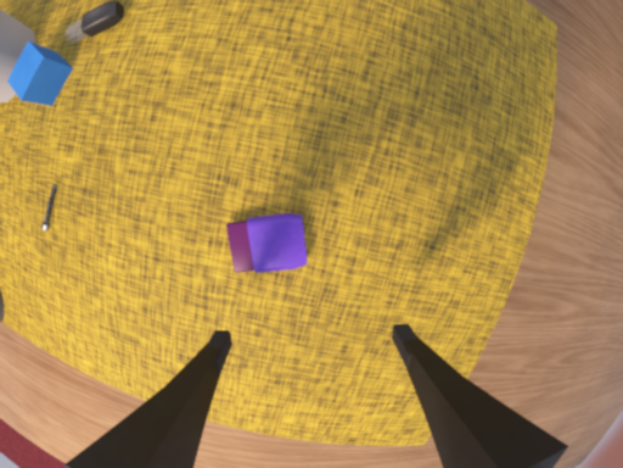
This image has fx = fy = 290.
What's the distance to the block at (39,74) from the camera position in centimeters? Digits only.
9.5
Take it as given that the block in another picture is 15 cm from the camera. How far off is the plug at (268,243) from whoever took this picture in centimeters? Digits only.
13.4
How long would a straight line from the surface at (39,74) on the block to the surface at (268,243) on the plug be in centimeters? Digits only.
17
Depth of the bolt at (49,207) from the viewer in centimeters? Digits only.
13.1
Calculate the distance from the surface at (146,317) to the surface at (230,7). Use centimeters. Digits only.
18.3
